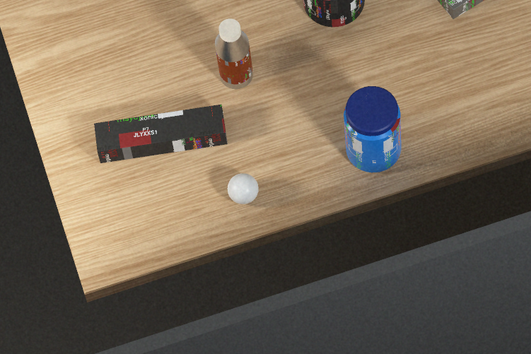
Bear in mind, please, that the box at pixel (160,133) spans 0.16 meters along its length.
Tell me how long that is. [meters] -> 0.16 metres
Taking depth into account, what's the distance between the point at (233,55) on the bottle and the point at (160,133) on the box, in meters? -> 0.13 metres
